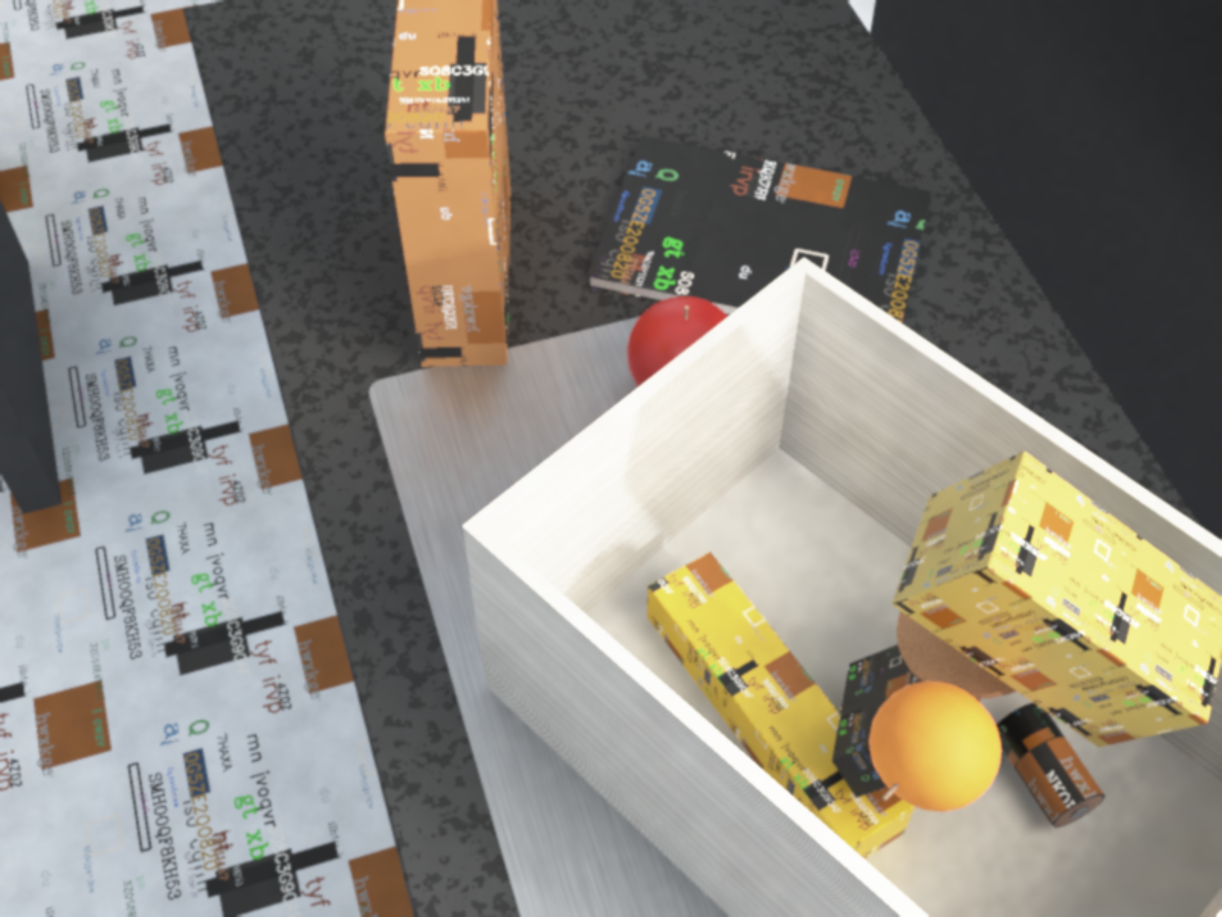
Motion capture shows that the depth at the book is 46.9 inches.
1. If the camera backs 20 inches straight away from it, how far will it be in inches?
That comes to 66.9 inches.
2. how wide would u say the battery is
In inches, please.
1.4 inches
